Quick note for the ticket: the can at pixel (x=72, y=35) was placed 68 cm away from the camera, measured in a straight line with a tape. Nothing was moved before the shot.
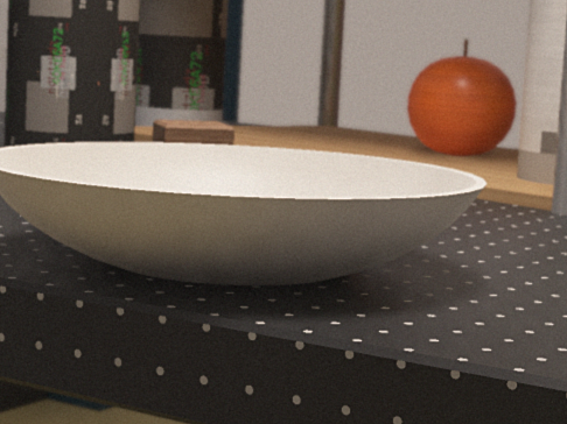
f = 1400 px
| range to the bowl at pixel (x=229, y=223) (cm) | 36.6 |
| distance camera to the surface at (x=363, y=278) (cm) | 42.9 |
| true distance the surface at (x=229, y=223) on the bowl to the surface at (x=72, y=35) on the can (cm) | 33.8 |
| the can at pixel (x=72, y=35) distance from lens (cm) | 68 |
